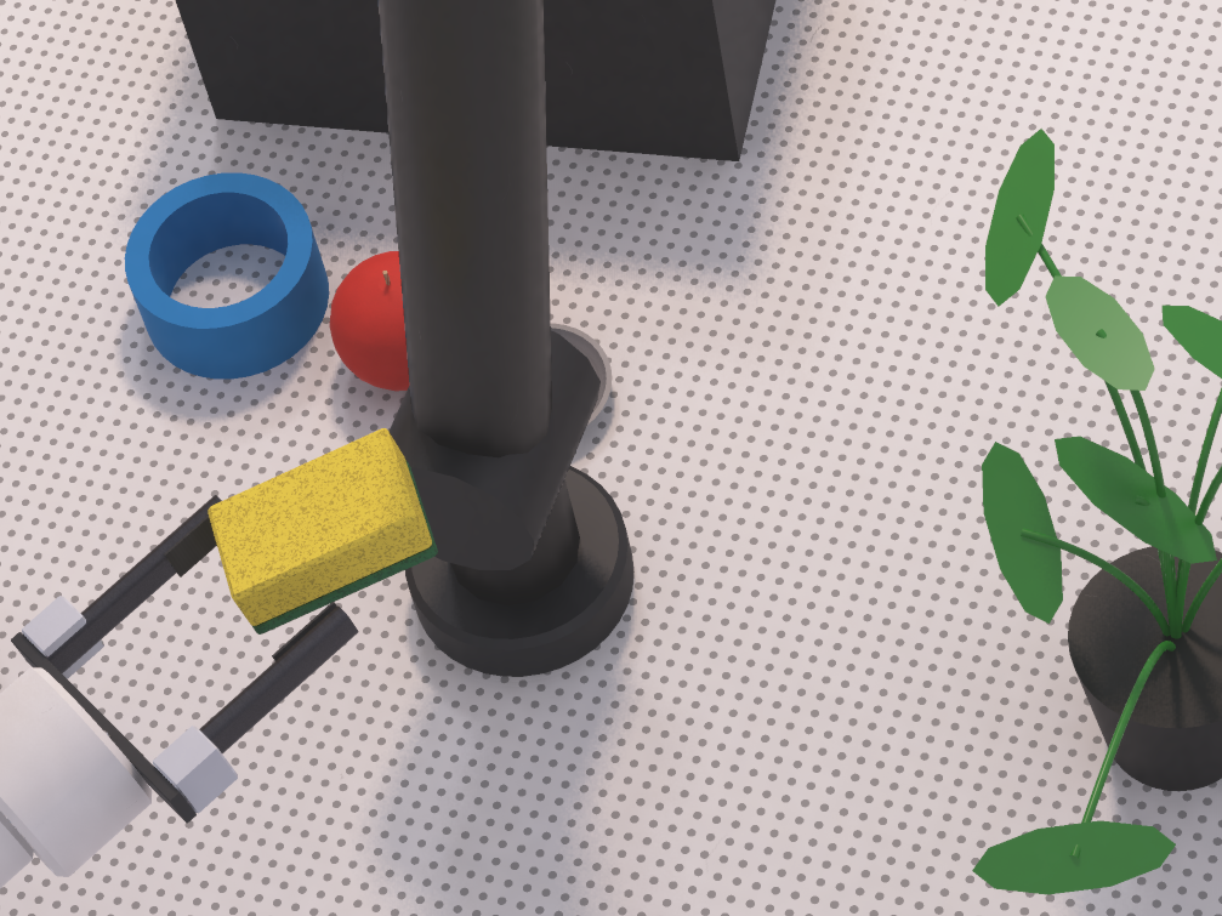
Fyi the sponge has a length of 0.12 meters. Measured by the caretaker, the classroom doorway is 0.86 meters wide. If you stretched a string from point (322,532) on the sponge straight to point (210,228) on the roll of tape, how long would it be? 0.61 meters
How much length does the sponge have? 0.12 meters
